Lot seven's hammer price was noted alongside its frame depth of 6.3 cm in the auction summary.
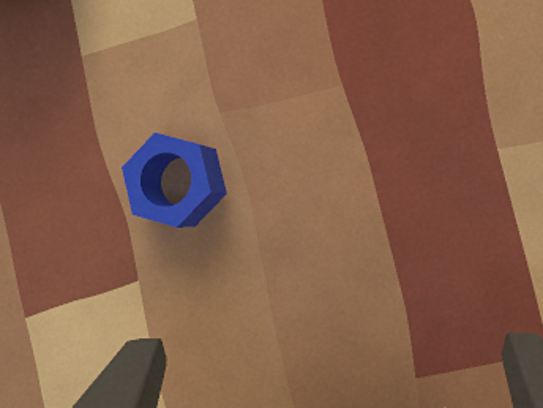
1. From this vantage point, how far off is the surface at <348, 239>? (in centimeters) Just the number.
18.5
